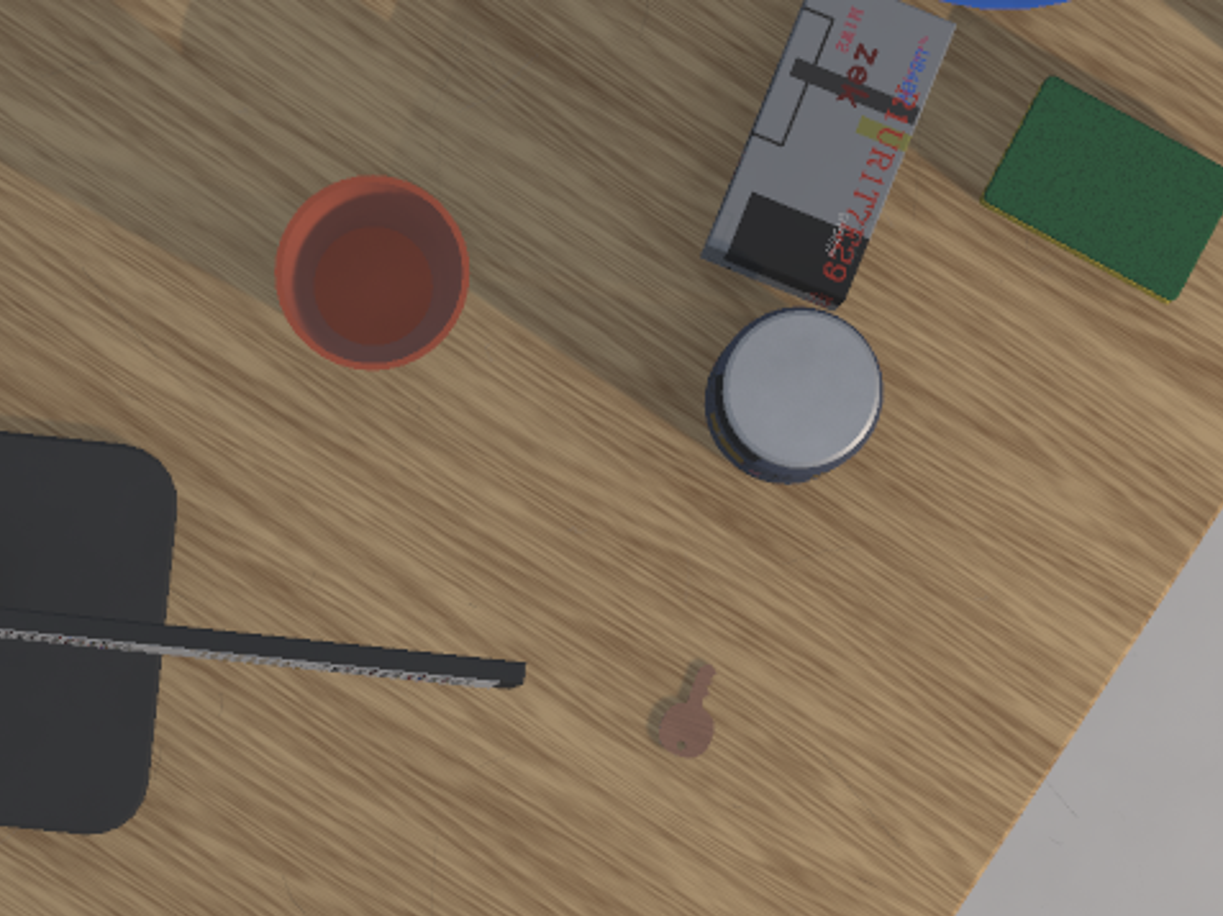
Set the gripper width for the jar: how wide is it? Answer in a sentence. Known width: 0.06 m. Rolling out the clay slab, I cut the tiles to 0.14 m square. For the jar, the width is 0.06 m.
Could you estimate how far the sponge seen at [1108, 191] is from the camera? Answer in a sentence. The sponge seen at [1108, 191] sits 2.08 m from the camera.
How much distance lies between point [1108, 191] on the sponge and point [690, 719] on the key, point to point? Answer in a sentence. The segment joining point [1108, 191] on the sponge and point [690, 719] on the key has a length of 0.23 m.
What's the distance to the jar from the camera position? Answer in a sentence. The camera is separated from the jar by 2.01 m.
